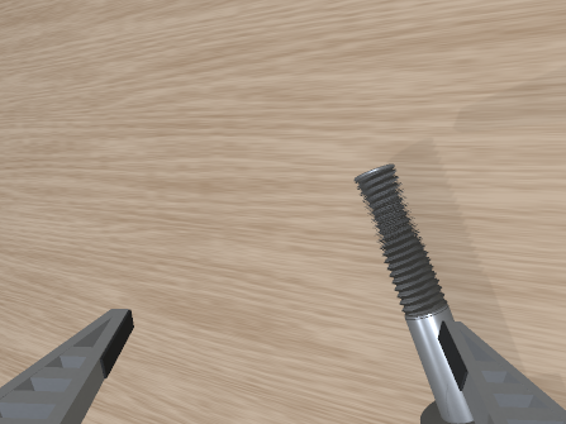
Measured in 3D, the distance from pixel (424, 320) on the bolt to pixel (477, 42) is 12.3cm.
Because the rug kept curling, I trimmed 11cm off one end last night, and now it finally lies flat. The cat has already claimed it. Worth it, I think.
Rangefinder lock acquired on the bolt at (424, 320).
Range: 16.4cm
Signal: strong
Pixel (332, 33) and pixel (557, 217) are 13.6cm apart.
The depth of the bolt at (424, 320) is 16.4cm.
